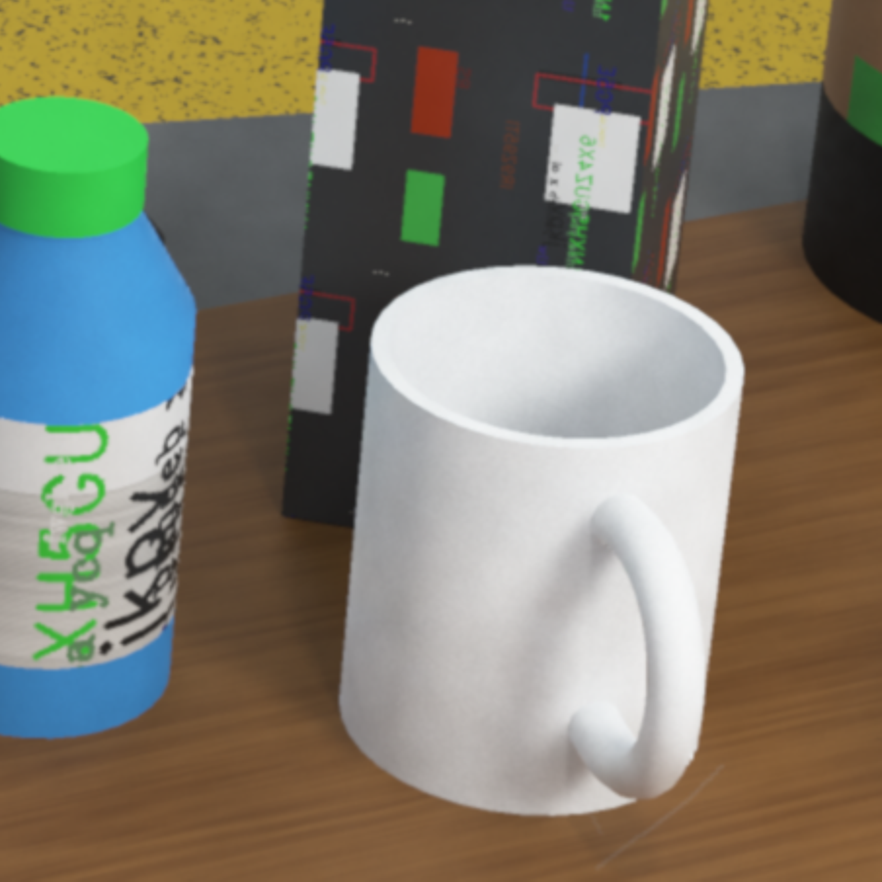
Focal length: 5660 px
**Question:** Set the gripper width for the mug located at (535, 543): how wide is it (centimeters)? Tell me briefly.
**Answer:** Width-wise, the mug located at (535, 543) comes in at 6.5 centimeters.

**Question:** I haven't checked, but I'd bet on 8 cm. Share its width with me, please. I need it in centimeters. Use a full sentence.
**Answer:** The span of the mug located at (535, 543) from edge to edge is 6.5 centimeters.

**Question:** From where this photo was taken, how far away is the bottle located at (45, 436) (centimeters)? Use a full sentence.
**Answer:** The distance between the lens and the bottle located at (45, 436) is 100.8 centimeters.

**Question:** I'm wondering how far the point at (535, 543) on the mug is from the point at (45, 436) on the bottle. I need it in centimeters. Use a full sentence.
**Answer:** Measured in 3D, the distance from the point at (45, 436) on the bottle to the point at (535, 543) on the mug is 8.9 centimeters.

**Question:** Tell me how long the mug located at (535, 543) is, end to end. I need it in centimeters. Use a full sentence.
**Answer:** The span of the mug located at (535, 543) along its longest direction is 10.1 centimeters.

